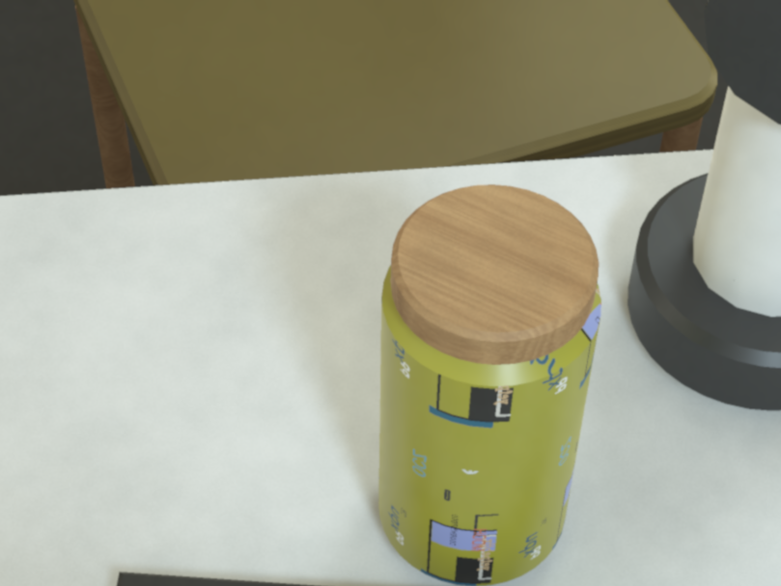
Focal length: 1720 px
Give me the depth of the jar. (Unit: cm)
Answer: 51.7 centimetres.
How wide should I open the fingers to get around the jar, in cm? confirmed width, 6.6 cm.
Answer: 6.6 centimetres.
